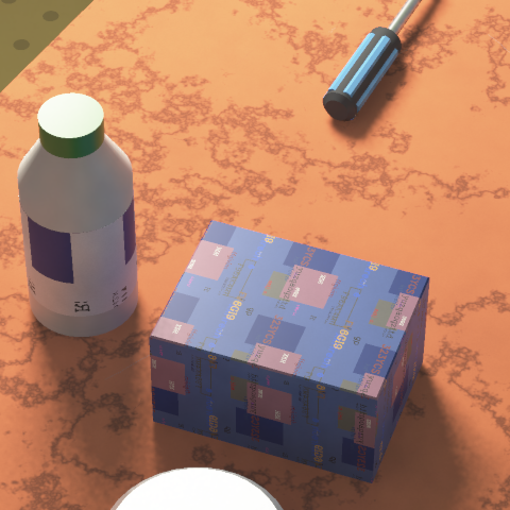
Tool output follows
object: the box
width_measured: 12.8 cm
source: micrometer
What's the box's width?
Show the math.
Actual size = 12.8 cm (your figure)
No estimate is needed, so the answer is 12.8 cm.
